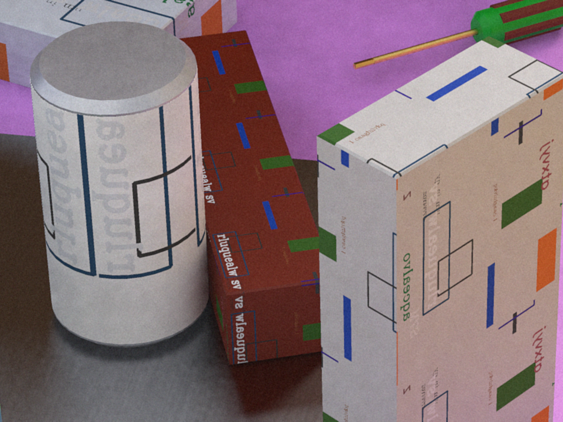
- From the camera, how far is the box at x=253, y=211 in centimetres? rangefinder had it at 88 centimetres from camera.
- 88 cm.
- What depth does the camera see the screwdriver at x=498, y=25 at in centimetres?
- Roughly 100.4 cm.
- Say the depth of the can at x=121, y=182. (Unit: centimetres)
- Roughly 82.8 cm.
